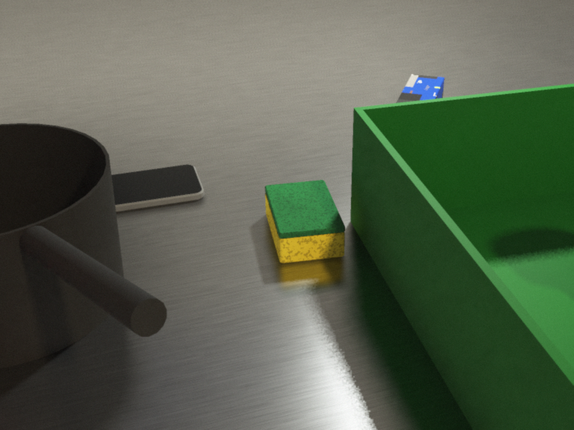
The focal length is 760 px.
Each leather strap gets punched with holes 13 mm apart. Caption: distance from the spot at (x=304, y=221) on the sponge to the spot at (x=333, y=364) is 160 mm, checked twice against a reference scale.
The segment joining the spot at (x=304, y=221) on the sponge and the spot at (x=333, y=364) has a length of 160 mm.
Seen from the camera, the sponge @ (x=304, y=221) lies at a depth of 699 mm.
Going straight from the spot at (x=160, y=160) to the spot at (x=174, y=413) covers 408 mm.
